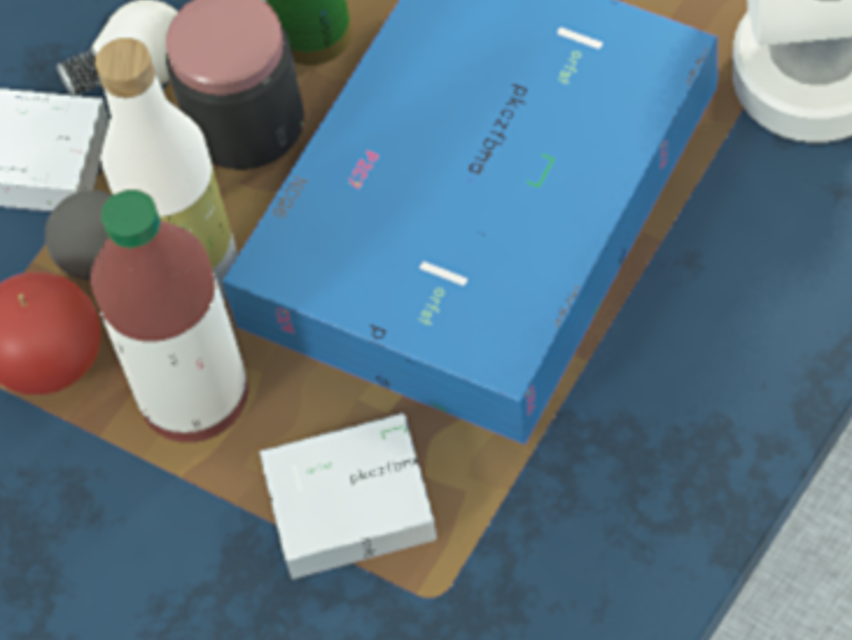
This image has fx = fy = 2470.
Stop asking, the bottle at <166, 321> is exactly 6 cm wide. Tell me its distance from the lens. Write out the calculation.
Physical span = 6.0 cm (as stated)
Edge pixels: (111, 332), (220, 296)
Span in pixels = √((220 - 111)² + (332 - 296)²) = 115 px
Distance = focal length × physical span / span in pixels = 2470 × 6.0 / 115 = 128.9 cm
